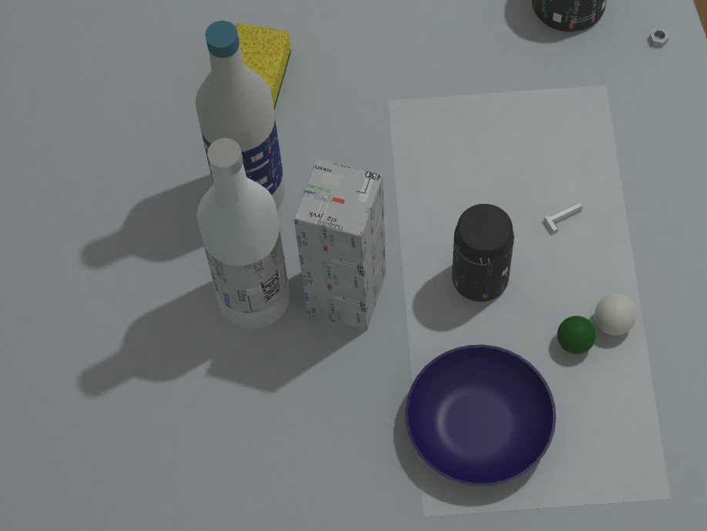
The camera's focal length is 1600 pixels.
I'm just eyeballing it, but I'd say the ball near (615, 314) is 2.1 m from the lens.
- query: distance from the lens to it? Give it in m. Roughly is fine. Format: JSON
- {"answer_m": 1.6}
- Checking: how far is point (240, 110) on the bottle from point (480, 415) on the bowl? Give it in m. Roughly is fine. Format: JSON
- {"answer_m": 0.4}
